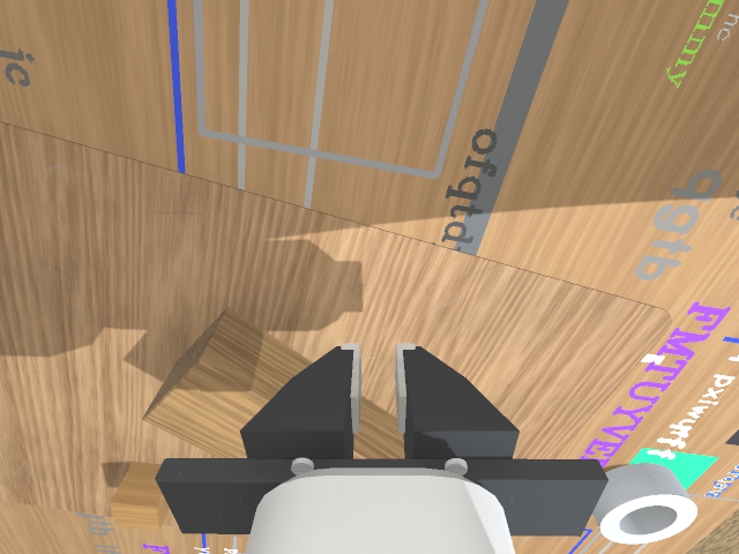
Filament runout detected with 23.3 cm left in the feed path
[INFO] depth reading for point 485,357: 19.3 cm
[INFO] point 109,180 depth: 14.8 cm
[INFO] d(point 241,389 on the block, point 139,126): 10.2 cm
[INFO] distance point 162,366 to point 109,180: 9.3 cm
